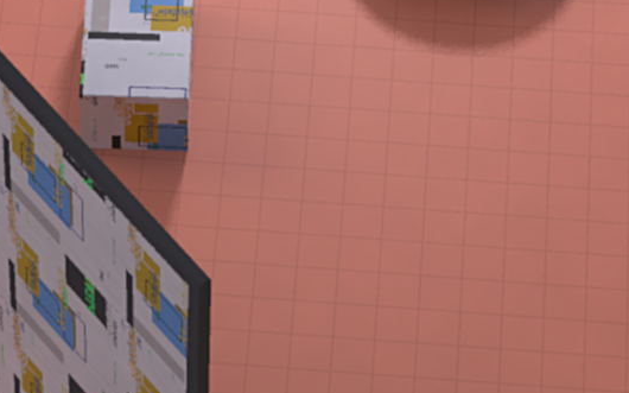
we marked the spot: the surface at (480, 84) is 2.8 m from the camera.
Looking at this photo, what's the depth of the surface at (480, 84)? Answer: The depth of the surface at (480, 84) is 2.8 m.
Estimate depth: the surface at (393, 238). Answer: Along the camera's viewing axis, the surface at (393, 238) is 2.72 m out.
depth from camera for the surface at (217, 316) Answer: Along the camera's viewing axis, the surface at (217, 316) is 2.67 m out.
